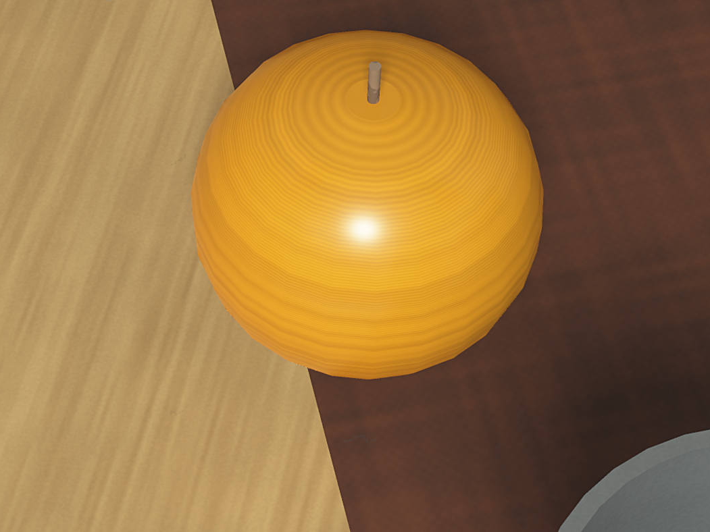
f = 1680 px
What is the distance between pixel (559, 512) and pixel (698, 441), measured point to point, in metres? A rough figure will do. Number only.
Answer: 0.11
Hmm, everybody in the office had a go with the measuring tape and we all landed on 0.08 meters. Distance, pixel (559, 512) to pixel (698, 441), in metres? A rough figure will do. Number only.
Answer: 0.08
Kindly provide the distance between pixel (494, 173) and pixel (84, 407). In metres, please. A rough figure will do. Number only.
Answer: 0.08
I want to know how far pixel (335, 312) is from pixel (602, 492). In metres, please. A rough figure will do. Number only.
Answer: 0.07
